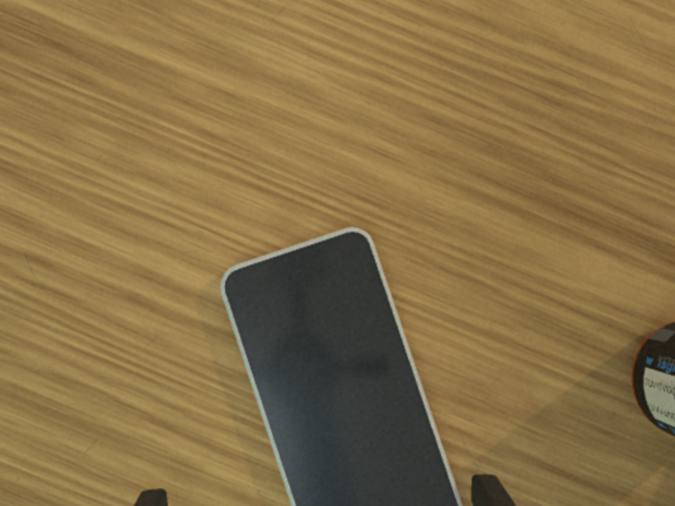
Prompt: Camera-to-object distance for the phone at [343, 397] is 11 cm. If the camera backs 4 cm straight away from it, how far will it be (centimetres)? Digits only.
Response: 15

